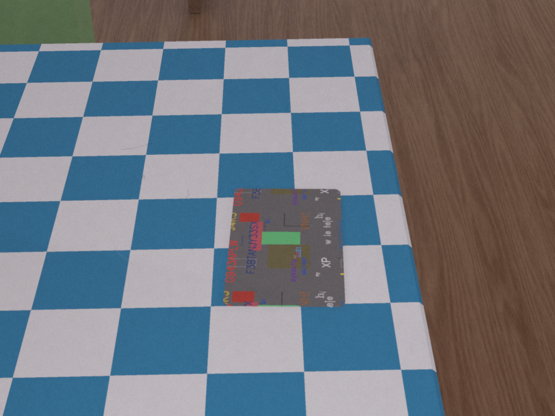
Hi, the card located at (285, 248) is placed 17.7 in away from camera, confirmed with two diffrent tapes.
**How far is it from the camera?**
17.7 in

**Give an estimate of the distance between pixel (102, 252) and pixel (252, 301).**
roughly 3.1 in

